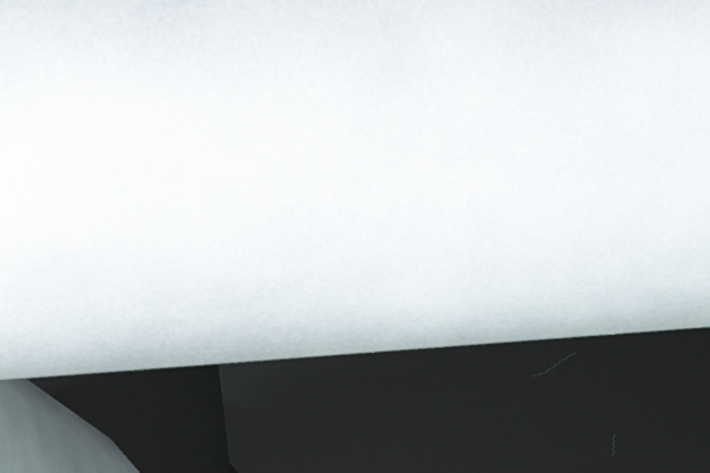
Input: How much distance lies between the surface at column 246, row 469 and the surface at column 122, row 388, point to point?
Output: Approx. 0.183 m.
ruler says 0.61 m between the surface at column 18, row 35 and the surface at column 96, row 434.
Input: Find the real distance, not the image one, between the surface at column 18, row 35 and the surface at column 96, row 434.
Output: 0.61 m.
